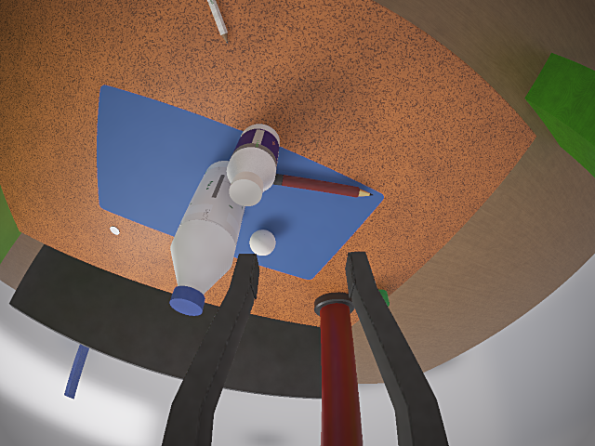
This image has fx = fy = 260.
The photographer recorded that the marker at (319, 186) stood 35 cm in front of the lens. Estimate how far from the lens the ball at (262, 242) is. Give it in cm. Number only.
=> 39.6
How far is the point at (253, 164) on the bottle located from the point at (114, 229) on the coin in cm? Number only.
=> 37.3
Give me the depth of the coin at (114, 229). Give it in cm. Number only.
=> 42.8
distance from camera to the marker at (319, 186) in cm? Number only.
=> 35
